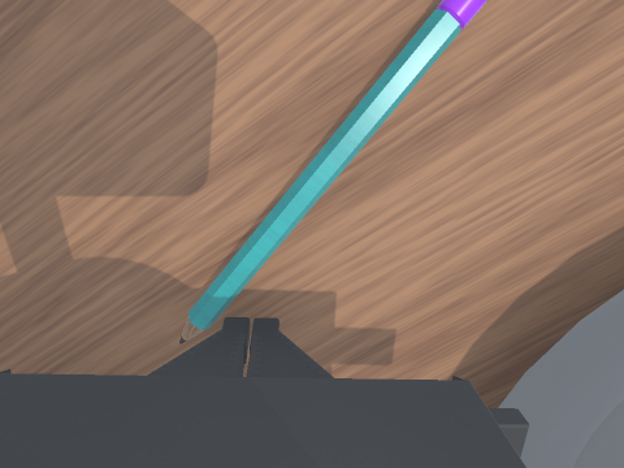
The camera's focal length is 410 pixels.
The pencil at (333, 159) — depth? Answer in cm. 11.8 cm.
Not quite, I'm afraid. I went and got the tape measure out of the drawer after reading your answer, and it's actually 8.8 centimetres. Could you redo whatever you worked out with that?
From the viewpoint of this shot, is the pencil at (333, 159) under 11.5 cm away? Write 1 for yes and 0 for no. 1
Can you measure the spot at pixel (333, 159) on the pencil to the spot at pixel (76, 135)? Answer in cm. 5.9 cm.
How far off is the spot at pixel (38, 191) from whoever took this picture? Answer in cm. 9.4 cm.
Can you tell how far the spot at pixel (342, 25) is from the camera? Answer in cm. 8.6 cm.
